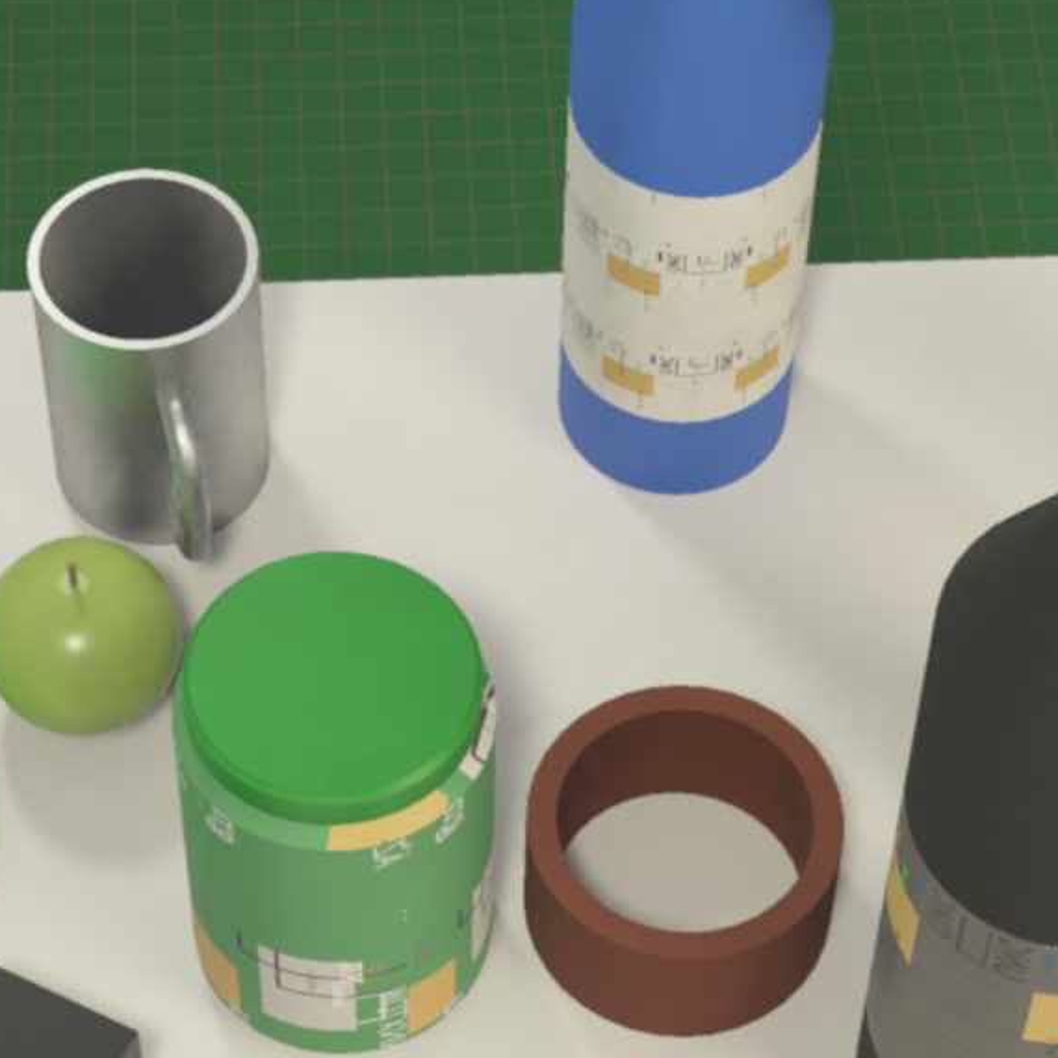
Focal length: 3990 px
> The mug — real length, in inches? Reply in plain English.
4.8 inches end to end.
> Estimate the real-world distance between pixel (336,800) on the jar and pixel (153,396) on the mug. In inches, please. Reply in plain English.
About 8 inches apart.
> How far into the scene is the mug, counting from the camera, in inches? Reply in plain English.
Estimated at 48 inches.
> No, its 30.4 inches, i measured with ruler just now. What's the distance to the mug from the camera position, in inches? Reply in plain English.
The answer is 30.4 inches.
